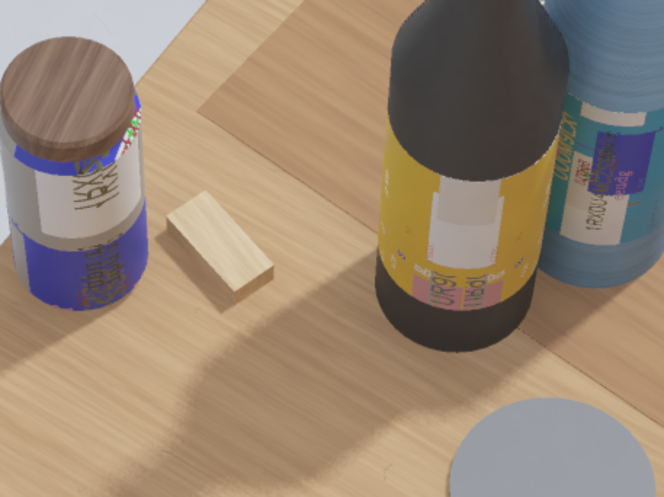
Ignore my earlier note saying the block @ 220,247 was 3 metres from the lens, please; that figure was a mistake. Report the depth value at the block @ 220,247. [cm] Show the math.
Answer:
Actual size: about 5.6 cm
Edge pixels: (182, 205), (258, 289)
Size in the image = sqrt((258 - 182)^2 + (289 - 205)^2) = 113 px
Focal length: about 3040 px
Depth = focal length * actual size / size in the image = 3040 * 5.6 / 113 = 150.7 cm
